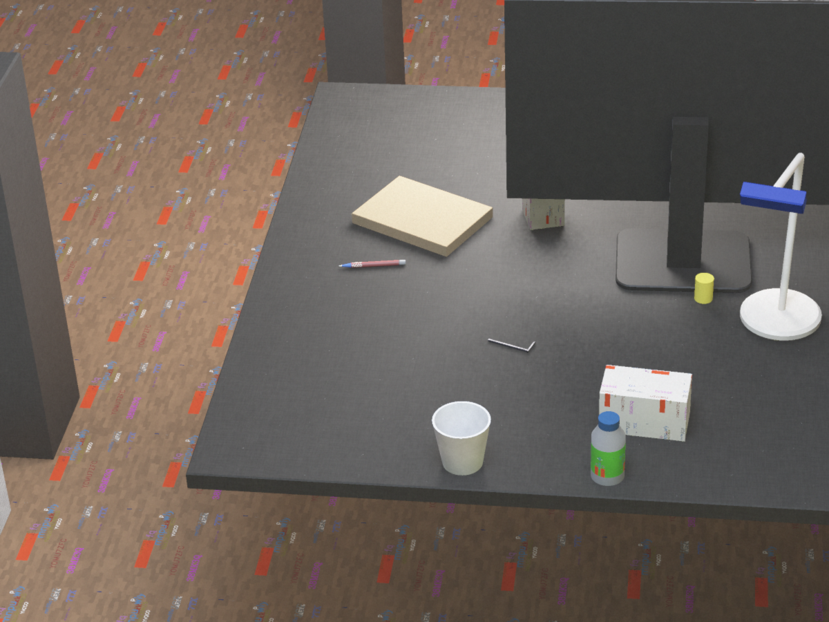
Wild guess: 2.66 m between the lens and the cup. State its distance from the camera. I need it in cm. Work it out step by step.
True size: about 7.1 cm
Endpoints: (436, 438), (486, 438)
Size in pixels = 486 - 436 = 50 px
Focal length: about 2000 px
Distance = focal length * true size / size in pixels = 2000 * 7.1 / 50 = 284.0 cm
